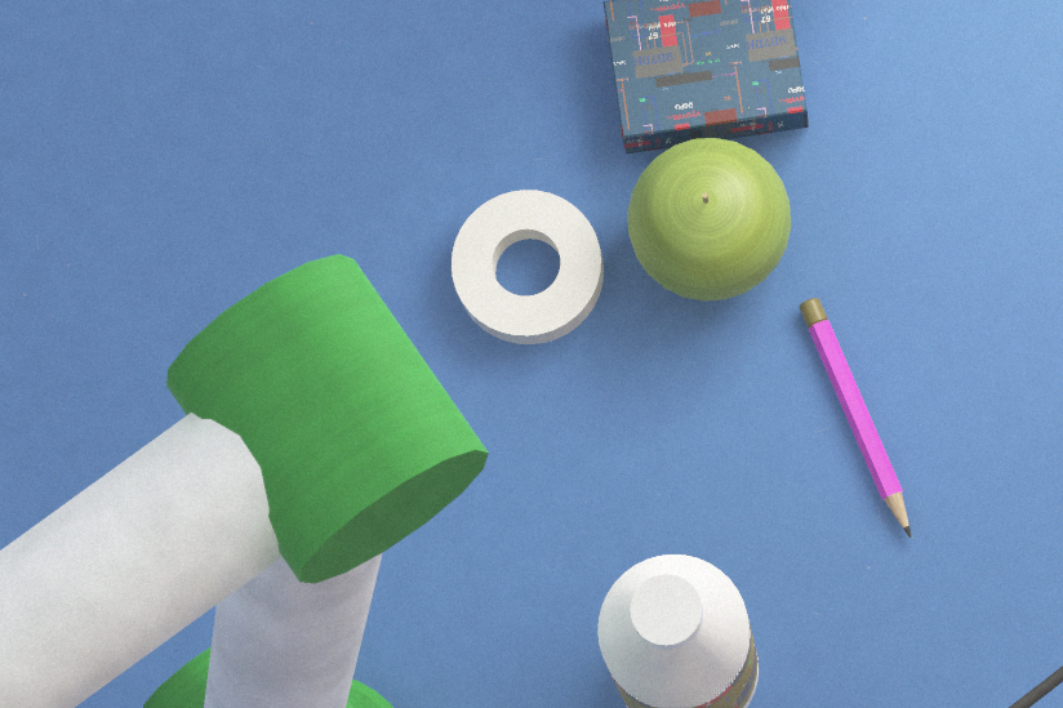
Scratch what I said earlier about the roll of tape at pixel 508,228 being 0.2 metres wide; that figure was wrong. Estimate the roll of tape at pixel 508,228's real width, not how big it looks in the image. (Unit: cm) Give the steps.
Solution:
Depth ≈ 201.7 cm
Endpoints: (460, 300), (594, 233)
Size in pixels = √((594 − 460)² + (300 − 233)²) = 150 px
Focal length ≈ 4350 px
Actual size = depth × size in pixels / focal length = 201.7 × 150 / 4350 = 7.0 cm
